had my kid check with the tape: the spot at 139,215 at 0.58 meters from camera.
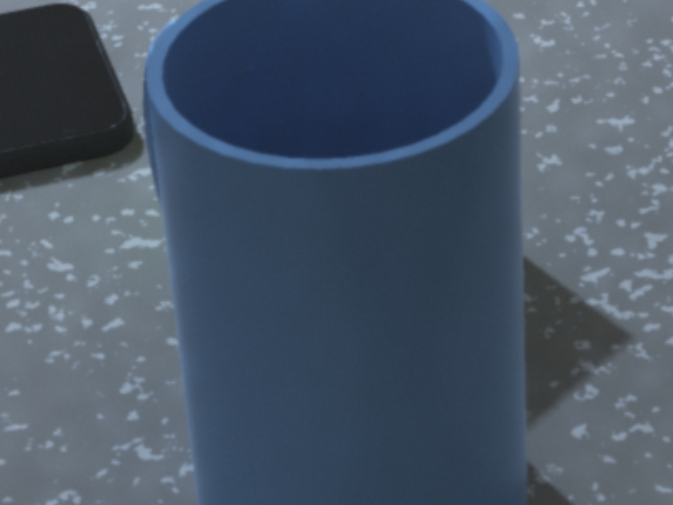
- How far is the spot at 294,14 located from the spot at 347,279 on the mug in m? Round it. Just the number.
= 0.06
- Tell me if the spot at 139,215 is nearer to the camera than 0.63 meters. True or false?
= True
